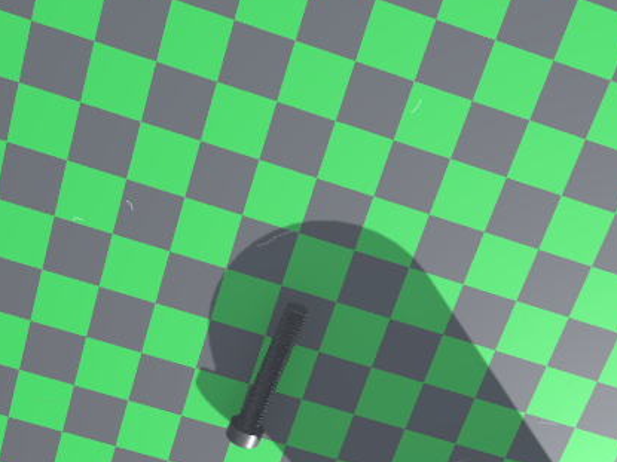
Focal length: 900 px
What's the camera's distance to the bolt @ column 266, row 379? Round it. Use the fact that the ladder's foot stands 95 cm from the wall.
23 cm
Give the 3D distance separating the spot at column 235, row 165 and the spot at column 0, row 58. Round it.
6 cm
